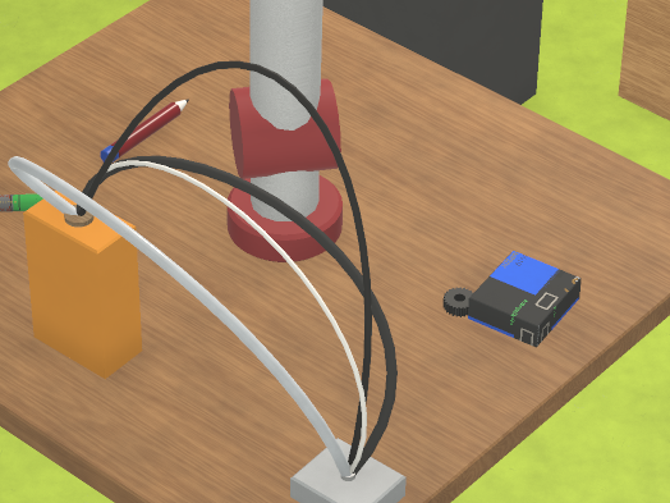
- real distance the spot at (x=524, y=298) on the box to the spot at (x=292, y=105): 1 foot.
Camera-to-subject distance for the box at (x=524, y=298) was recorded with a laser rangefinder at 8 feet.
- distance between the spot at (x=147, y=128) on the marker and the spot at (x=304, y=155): 1 foot.
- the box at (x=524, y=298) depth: 8 feet.
